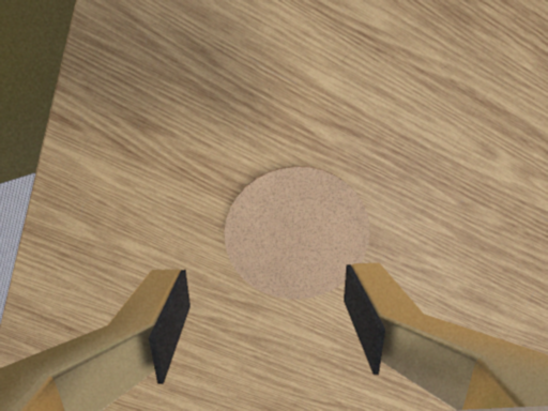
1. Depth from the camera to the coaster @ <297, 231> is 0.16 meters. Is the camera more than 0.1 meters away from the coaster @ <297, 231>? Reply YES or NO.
YES
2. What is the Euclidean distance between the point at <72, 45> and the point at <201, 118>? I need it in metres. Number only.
0.06
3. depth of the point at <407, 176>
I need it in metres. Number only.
0.15
